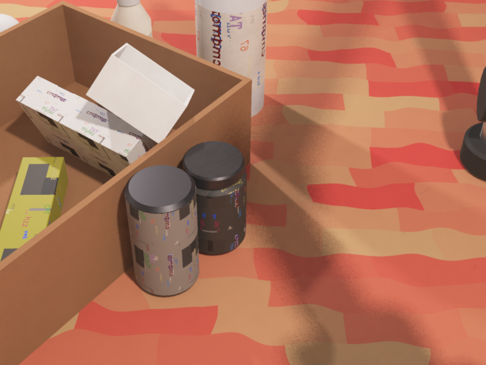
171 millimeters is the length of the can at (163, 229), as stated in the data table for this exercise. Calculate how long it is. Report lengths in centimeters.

17.1

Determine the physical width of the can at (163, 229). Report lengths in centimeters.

8.3

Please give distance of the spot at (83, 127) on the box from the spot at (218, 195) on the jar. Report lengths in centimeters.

23.9

